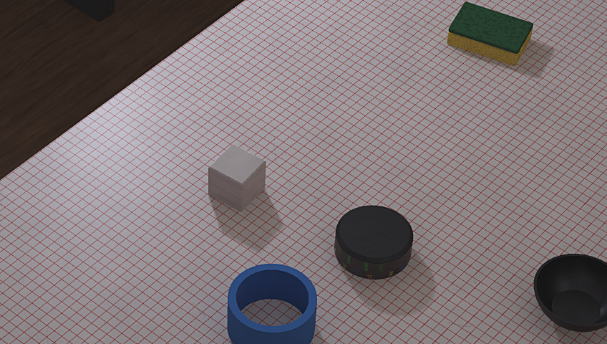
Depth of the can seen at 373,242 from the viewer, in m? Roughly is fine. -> approximately 1.9 m
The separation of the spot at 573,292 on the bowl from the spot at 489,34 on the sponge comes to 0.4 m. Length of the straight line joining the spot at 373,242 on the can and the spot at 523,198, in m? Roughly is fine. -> approximately 0.2 m
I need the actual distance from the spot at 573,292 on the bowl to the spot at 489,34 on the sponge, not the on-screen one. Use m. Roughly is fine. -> 0.4 m
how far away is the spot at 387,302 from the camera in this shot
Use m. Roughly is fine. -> approximately 1.8 m
